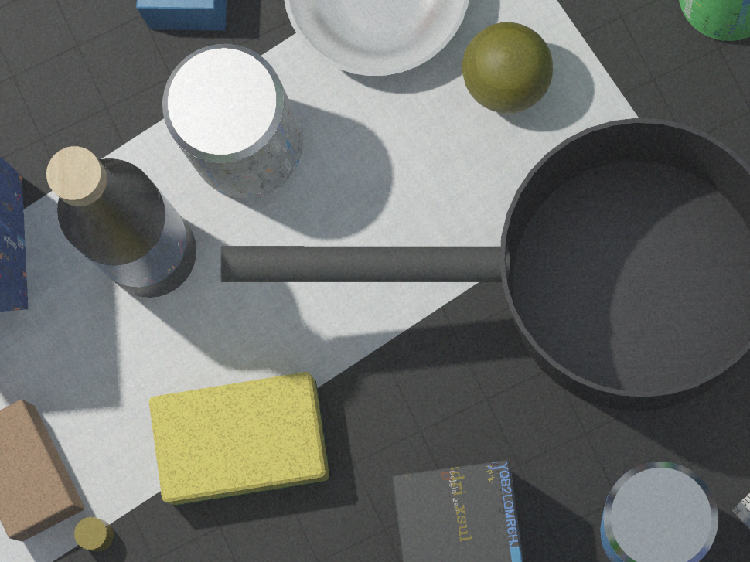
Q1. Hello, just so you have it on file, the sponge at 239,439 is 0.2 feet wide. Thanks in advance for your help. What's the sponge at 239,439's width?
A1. 0.2 feet

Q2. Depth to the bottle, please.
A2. About 3.7 feet

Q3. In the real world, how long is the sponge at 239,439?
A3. About 0.3 feet

